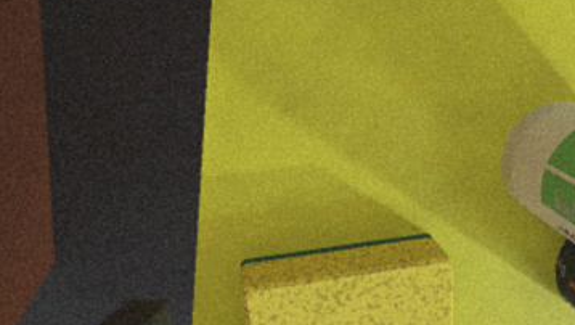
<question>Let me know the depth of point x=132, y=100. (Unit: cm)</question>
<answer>117.9</answer>
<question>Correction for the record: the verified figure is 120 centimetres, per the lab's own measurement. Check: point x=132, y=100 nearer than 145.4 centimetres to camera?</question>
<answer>yes</answer>
